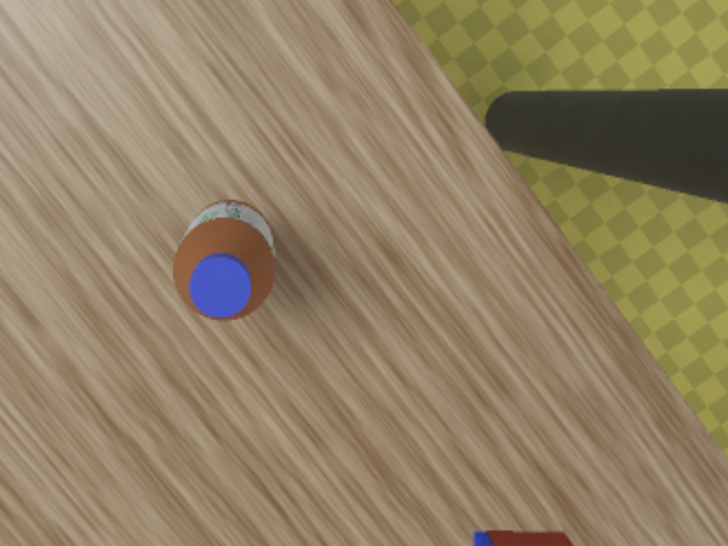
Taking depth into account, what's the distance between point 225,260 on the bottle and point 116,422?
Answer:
The distance from point 225,260 on the bottle to point 116,422 is 0.2m.
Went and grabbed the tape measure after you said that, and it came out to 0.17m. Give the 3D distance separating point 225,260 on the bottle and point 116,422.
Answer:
The 3D distance between point 225,260 on the bottle and point 116,422 comes to 0.17m.
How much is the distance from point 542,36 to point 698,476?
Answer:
The vector from point 542,36 to point 698,476 has a length of 0.71m.
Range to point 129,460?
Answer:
Along the camera's viewing axis, point 129,460 is 0.49m out.
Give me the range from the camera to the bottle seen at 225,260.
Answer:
The depth of the bottle seen at 225,260 is 0.36m.
